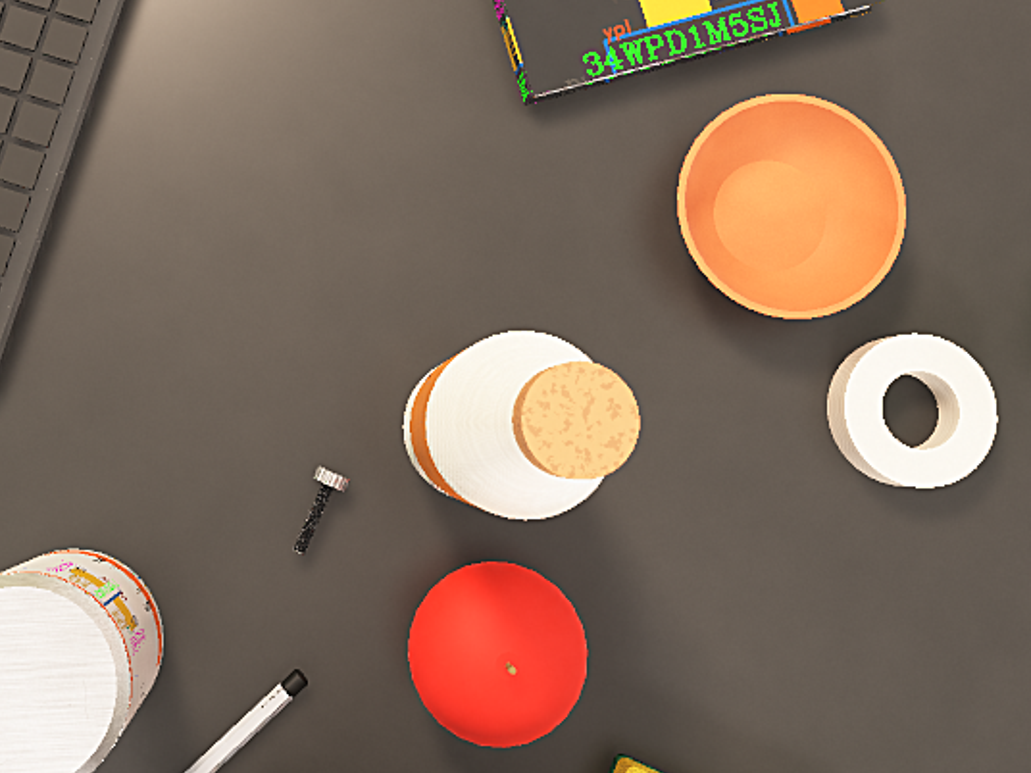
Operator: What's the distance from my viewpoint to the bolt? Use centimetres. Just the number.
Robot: 56.1
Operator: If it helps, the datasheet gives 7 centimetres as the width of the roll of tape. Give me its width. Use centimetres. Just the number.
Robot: 7
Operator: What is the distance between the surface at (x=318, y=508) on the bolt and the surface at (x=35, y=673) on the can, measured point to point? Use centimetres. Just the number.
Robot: 15.5
